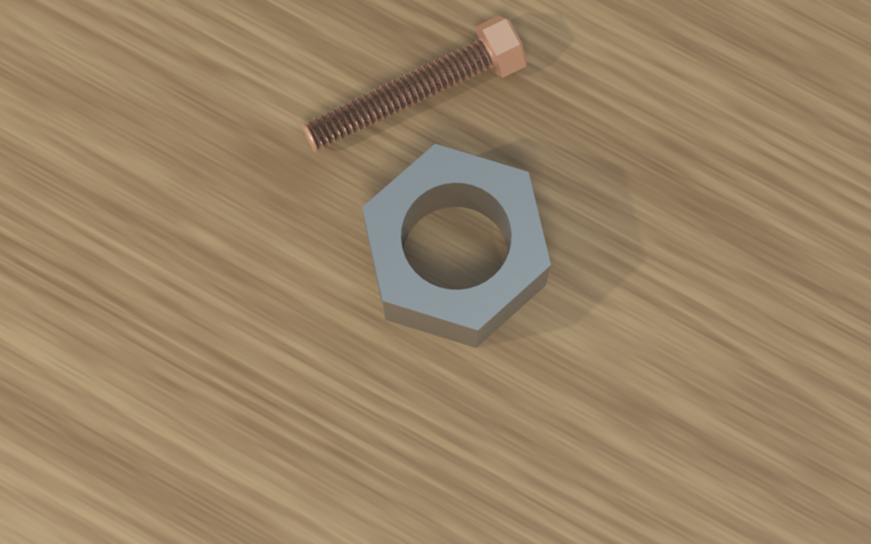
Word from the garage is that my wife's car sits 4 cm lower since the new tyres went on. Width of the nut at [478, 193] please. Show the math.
Distance ≈ 42.6 cm
Edge pixels: (373, 263), (541, 227)
Apparent span = √((541 − 373)² + (263 − 227)²) = 172 px
Focal length ≈ 1900 px
Physical span = distance × apparent span ÷ focal length = 42.6 × 172 ÷ 1900 = 3.9 cm
